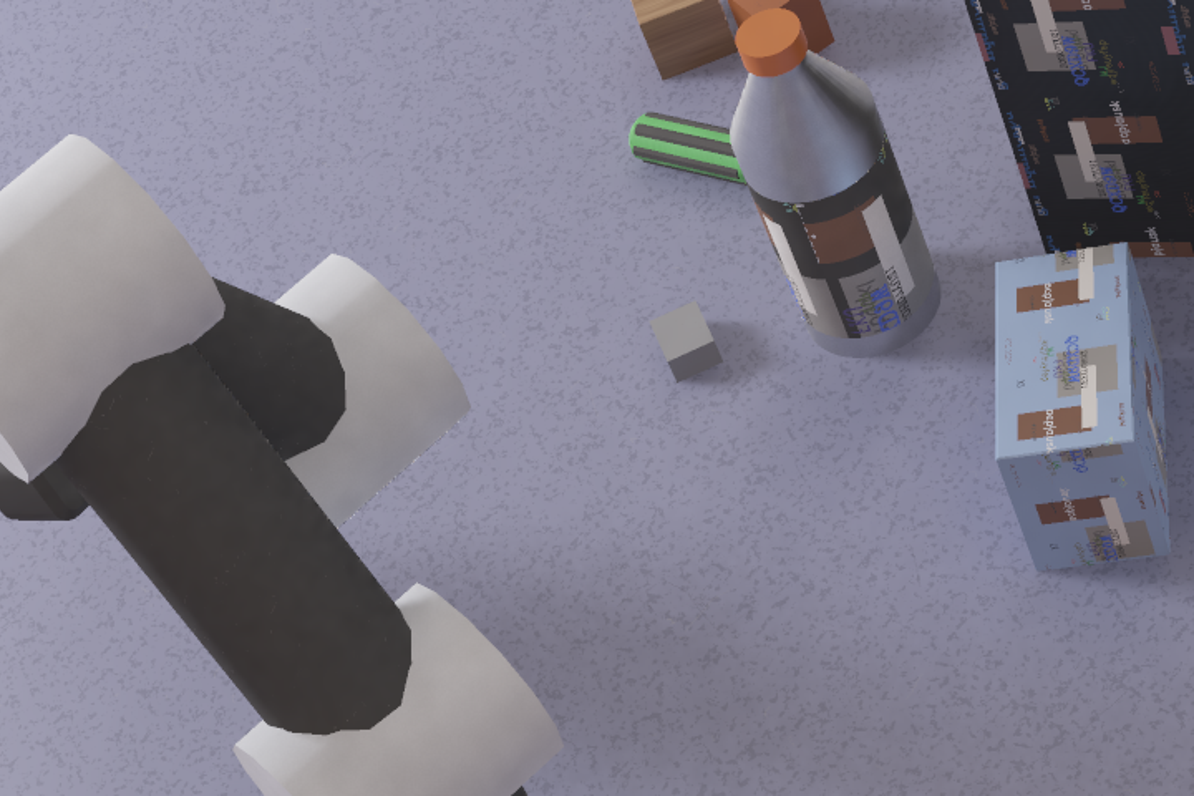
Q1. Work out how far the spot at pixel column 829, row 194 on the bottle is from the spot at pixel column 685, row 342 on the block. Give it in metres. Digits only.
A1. 0.14

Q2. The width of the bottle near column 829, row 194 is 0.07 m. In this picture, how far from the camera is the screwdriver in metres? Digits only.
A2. 1.78

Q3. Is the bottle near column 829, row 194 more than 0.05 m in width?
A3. Yes.

